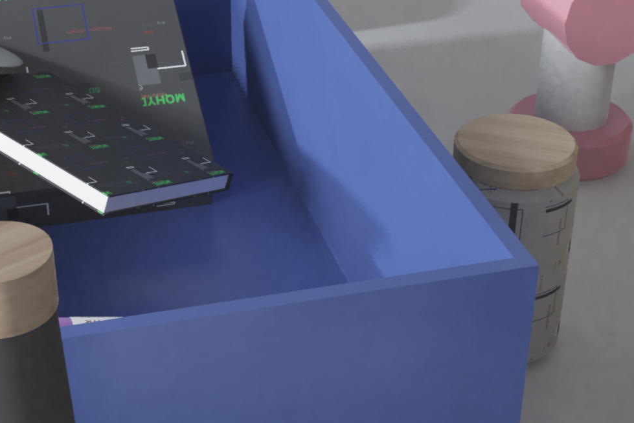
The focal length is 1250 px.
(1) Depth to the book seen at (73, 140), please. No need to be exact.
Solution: around 0.79 m
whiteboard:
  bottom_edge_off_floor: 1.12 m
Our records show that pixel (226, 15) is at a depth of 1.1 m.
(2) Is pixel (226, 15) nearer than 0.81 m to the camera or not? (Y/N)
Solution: N
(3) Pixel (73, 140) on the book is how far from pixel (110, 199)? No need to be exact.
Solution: around 0.08 m
